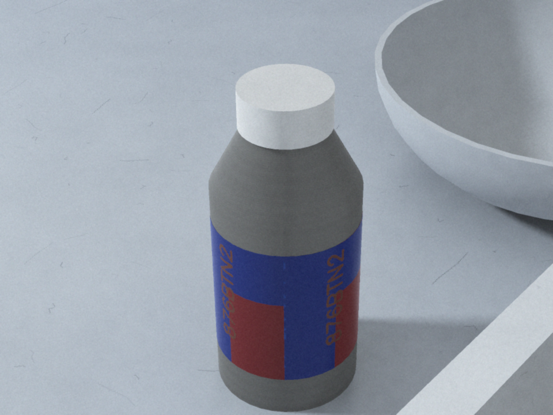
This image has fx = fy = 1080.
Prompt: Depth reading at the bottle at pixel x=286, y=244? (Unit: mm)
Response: 328 mm

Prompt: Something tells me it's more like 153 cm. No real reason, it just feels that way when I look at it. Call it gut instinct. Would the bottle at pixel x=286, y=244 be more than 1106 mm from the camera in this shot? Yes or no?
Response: No

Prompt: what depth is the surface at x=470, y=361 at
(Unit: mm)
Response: 214 mm

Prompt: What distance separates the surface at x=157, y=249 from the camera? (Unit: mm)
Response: 446 mm

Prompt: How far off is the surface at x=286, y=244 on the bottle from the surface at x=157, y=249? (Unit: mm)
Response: 129 mm

